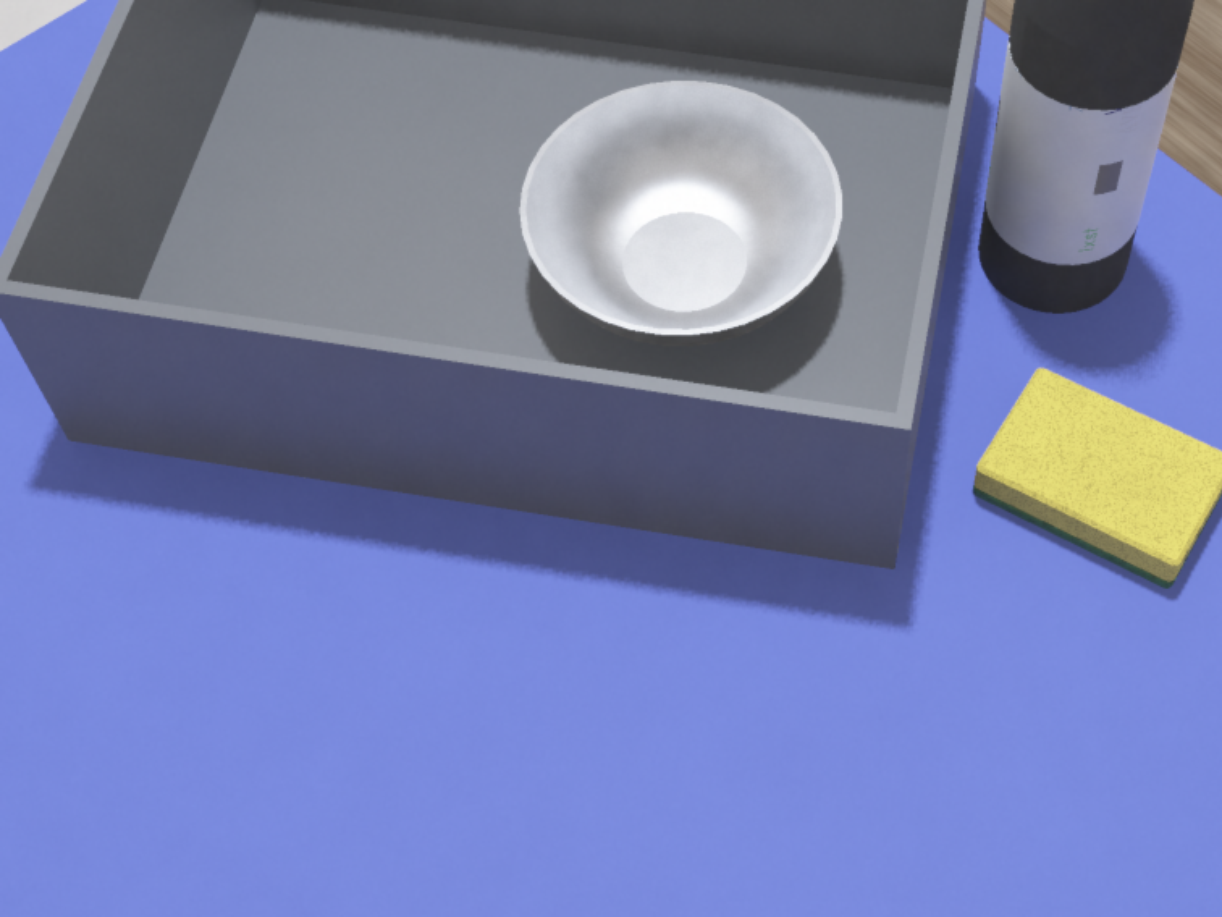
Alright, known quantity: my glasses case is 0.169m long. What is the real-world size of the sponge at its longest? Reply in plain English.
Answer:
Around 0.104m, longest side.
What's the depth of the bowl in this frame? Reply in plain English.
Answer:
1.03m, roughly.
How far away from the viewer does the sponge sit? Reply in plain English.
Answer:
About 0.931m.
